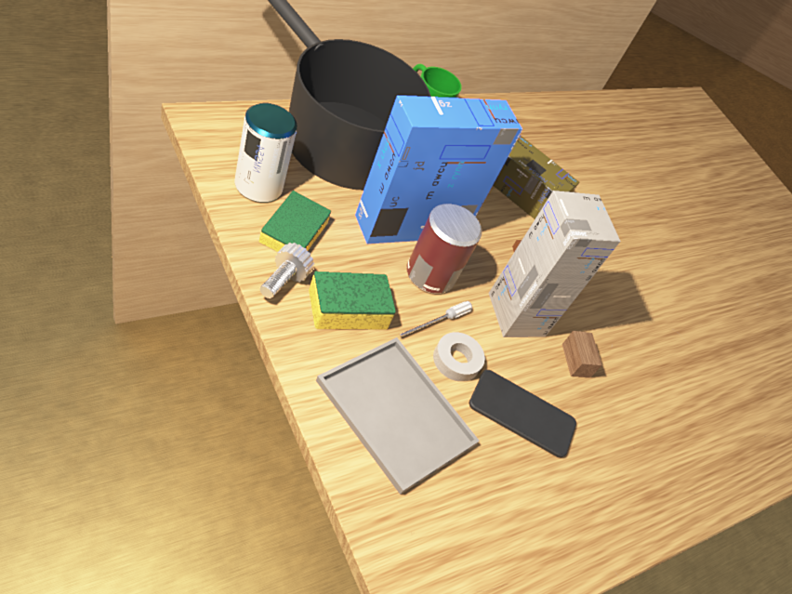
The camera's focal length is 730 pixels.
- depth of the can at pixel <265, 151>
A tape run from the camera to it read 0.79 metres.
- Based on your figure, 0.79 metres.
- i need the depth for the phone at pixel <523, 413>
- That's 0.807 metres.
